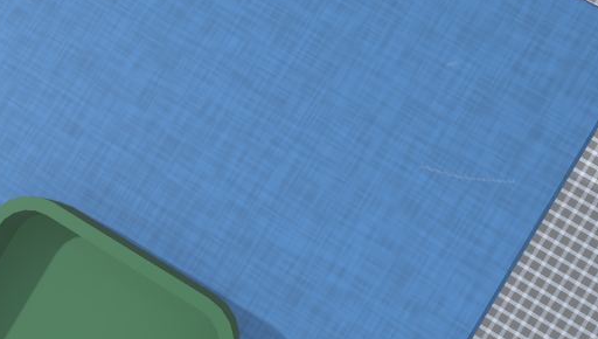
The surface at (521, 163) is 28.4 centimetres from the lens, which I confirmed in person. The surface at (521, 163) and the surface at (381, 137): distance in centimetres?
6.4 centimetres
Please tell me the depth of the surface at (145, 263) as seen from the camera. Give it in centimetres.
25.2 centimetres
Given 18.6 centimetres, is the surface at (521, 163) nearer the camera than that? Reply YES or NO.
NO
